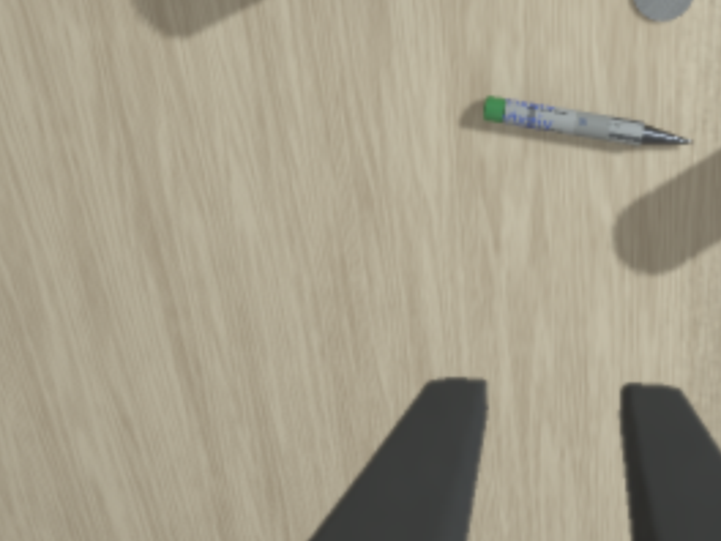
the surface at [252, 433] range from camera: 46cm
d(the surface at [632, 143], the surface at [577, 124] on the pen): 2.5cm
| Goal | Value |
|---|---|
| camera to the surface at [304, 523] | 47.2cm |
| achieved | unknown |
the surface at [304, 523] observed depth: 47.6cm
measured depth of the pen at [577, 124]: 34.6cm
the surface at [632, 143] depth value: 34.5cm
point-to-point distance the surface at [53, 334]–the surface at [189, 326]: 6.9cm
